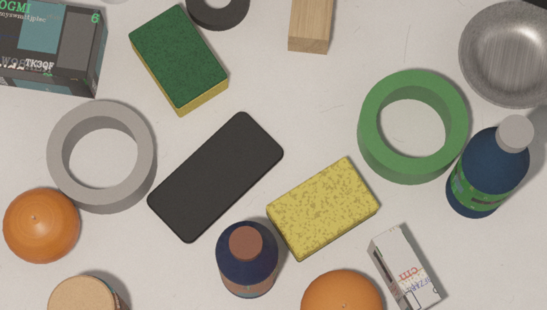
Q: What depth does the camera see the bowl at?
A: About 131.7 centimeters
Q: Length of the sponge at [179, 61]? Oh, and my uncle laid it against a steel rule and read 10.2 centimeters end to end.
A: 10.2 centimeters
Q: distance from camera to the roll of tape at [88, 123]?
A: About 127.7 centimeters
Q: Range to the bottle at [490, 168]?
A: About 112.5 centimeters
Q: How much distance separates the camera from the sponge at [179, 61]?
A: About 128.2 centimeters
